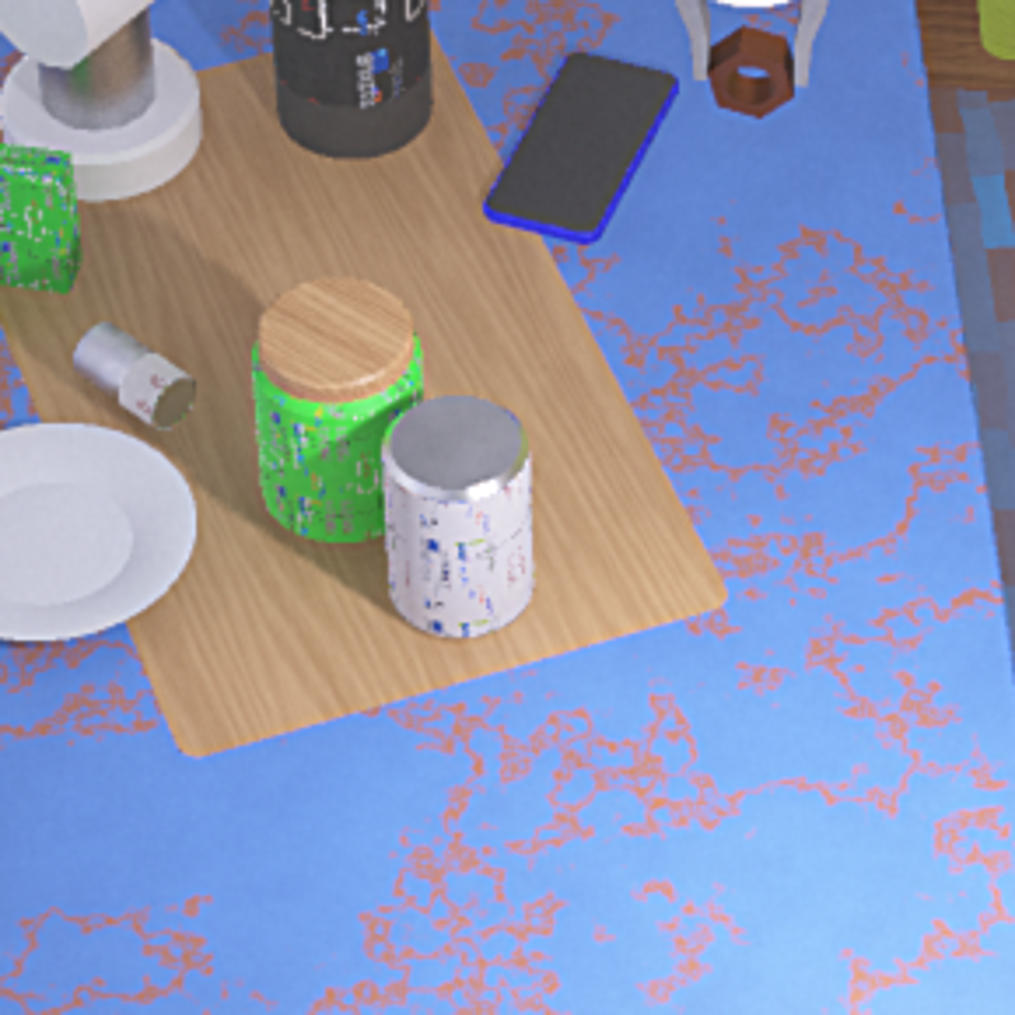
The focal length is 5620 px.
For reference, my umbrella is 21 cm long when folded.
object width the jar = 8 cm
